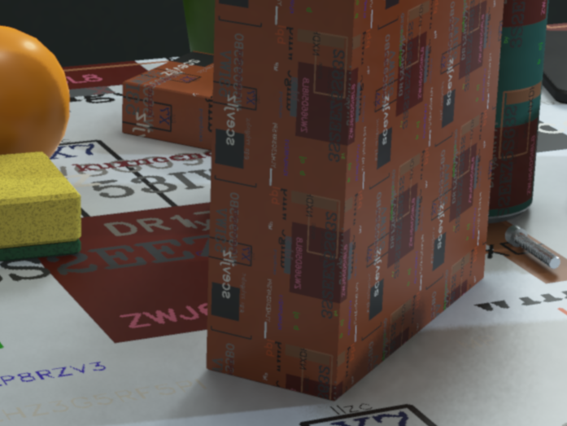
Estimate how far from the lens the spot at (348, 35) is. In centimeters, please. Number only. 74
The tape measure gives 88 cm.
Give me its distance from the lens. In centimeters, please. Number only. 88
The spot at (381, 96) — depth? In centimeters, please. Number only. 92
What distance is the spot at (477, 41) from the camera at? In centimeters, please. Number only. 101.7
